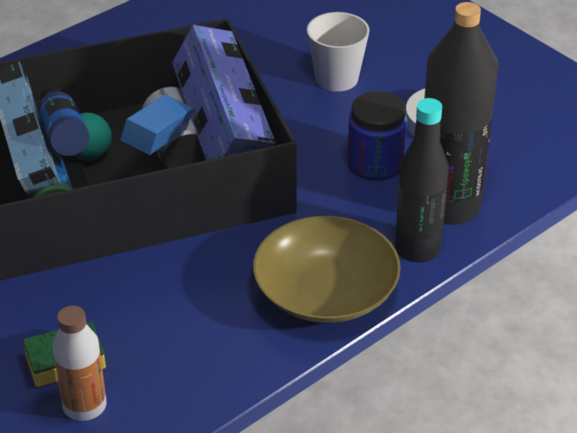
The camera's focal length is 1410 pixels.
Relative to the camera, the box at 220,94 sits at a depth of 185 cm.
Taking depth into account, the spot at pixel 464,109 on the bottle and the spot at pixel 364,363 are 104 cm apart.
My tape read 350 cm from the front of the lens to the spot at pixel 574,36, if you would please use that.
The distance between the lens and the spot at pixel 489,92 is 174 cm.
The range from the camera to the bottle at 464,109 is 174 cm.
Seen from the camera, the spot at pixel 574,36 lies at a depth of 350 cm.
